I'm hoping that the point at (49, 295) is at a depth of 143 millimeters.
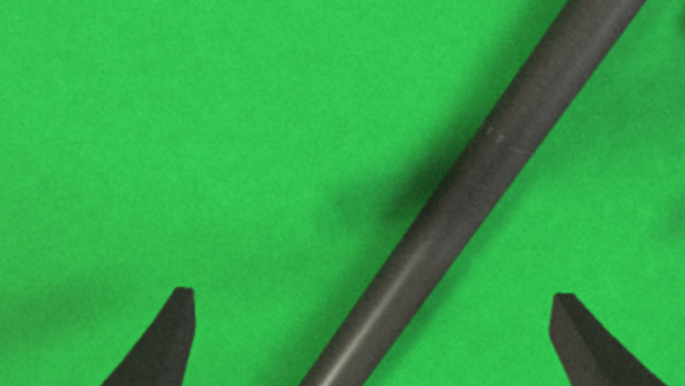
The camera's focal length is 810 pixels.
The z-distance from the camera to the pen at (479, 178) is 138 millimeters.
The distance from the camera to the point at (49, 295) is 156 millimeters.
